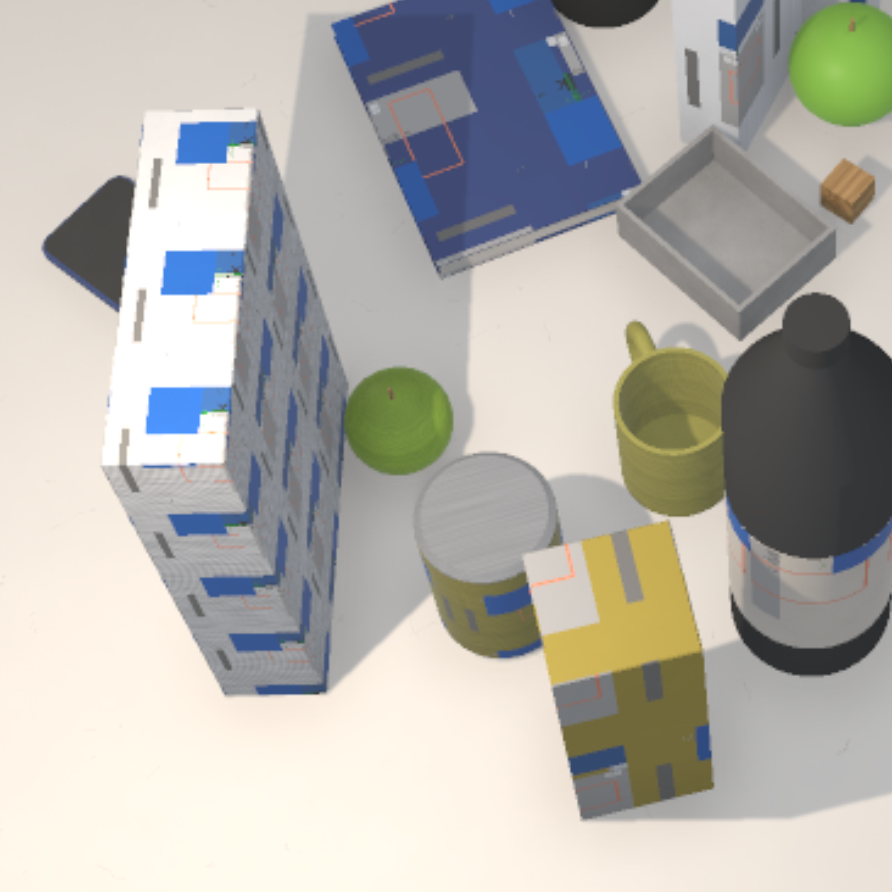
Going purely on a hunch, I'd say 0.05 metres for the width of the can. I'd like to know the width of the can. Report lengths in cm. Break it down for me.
Depth ≈ 126.5 cm
Opposite edges: (426, 572), (561, 538)
Span in pixels = √((561 - 426)² + (572 - 538)²) = 139 px
Focal length ≈ 2480 px
Actual span = depth · span in pixels / focal length = 126.5 · 139 / 2480 = 7.1 cm
